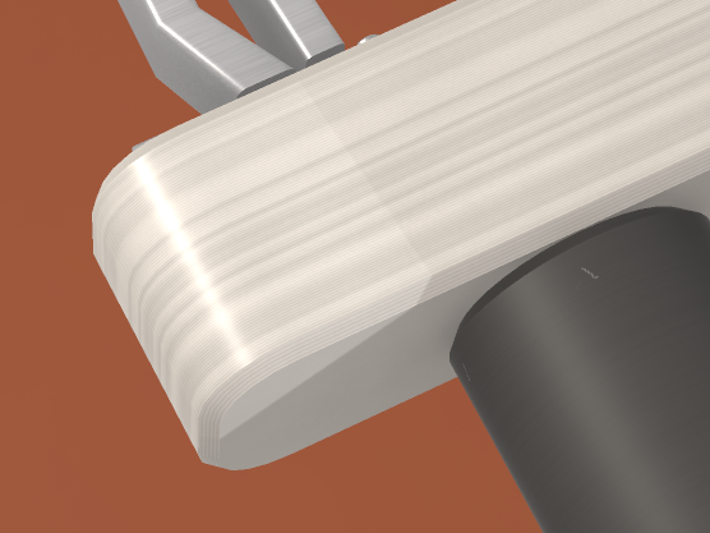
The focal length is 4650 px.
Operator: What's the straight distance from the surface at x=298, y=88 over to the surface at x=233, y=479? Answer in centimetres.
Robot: about 112.3 centimetres
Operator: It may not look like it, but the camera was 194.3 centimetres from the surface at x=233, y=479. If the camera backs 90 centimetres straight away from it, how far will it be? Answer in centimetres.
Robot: 284.3 centimetres
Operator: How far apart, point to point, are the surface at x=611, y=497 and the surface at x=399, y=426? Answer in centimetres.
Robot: about 114.5 centimetres
